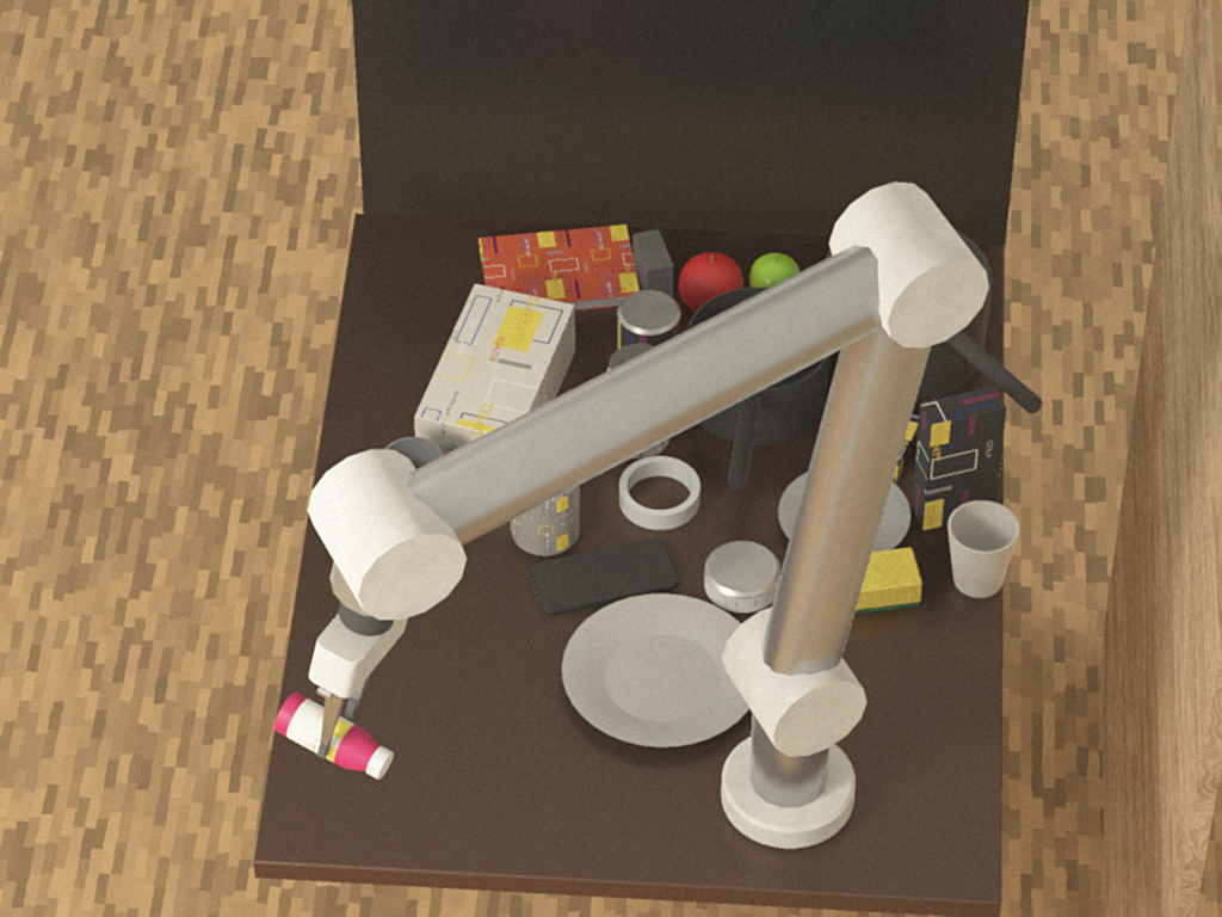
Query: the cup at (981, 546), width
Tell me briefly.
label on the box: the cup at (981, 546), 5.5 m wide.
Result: 5.5 m can't be right. It looks like about 0.07 m.
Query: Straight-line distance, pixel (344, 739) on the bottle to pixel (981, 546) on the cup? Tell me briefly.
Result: The distance is about 0.97 m.
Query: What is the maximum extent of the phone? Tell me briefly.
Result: I make the phone about 0.16 m.
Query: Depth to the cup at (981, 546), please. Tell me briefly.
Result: About 4.83 m from the camera.
